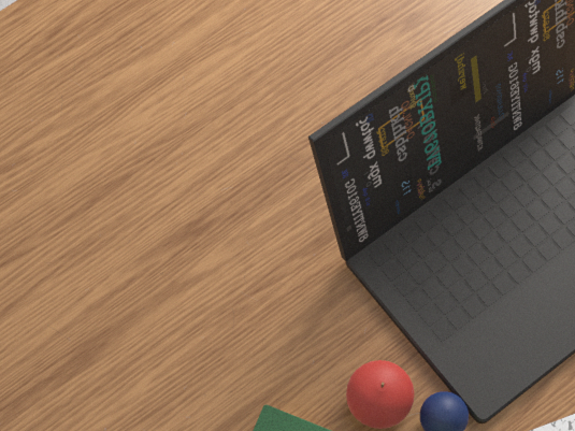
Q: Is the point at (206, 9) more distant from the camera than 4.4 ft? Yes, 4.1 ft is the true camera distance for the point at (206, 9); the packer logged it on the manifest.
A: no
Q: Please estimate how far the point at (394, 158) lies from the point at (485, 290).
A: It comes to 0.5 ft.
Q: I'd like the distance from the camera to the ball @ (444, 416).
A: 3.5 ft.
